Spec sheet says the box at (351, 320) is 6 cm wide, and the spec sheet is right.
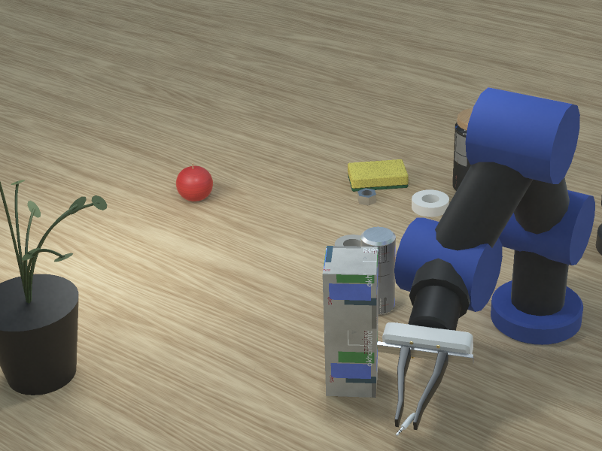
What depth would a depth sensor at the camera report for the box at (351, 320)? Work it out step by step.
Physical span ≈ 6.0 cm (given)
Edges: (324, 321), (377, 321)
Span in the image = 377 − 324 = 53 px
Focal length ≈ 1060 px
Depth = focal length × physical span / span in the image = 1060 × 6.0 / 53 = 120.0 cm
